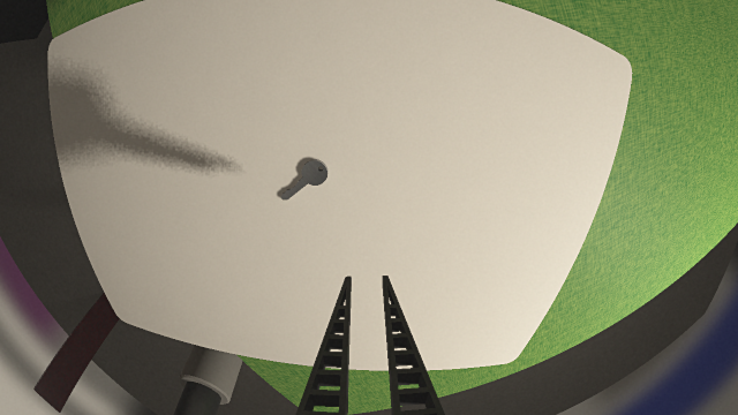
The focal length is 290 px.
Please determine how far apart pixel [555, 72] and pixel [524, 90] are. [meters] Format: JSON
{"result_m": 0.034}

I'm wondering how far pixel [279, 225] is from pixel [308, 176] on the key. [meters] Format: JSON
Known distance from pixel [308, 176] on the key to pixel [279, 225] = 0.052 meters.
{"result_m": 0.052}

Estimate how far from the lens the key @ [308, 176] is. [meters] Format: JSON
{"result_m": 0.207}

